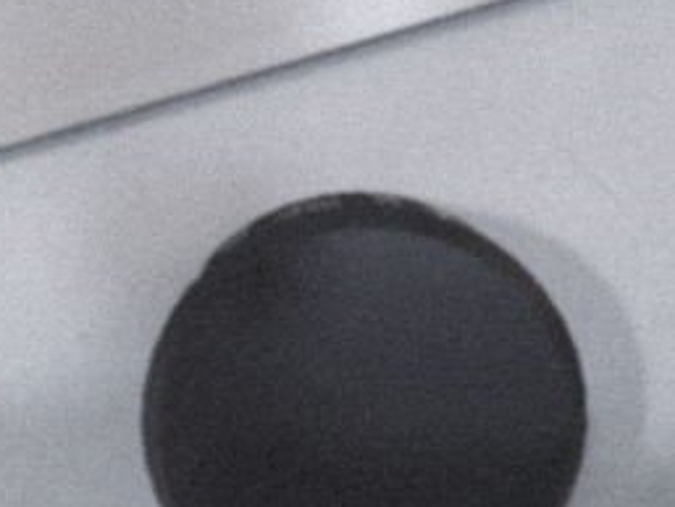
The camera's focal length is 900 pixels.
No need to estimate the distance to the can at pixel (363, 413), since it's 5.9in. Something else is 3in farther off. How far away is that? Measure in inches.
That comes to 8.9in.
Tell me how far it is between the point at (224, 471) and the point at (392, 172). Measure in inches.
Straight line: 2.6in.
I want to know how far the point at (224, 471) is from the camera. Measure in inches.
The camera is 5.9in from the point at (224, 471).
